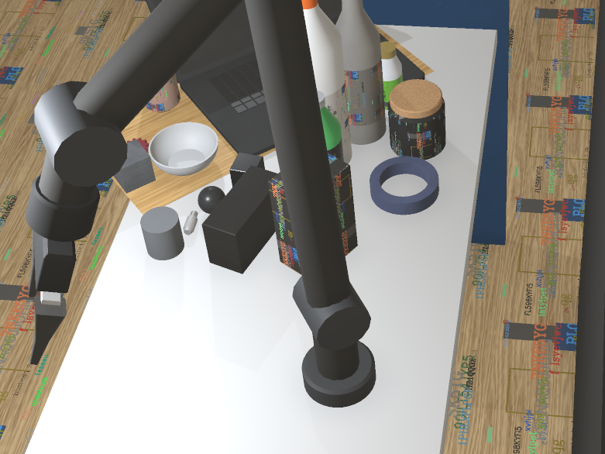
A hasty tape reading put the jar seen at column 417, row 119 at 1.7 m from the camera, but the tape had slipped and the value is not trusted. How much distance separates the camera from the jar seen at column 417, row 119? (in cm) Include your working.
Real span: about 12.2 cm
Edge pixels: (415, 79), (417, 157)
Apparent span = sqrt((417 - 415)^2 + (157 - 79)^2) = 78 px
Focal length: about 1290 px
Distance from the camera = focal length * real span / apparent span = 1290 * 12.2 / 78 = 201.8 cm
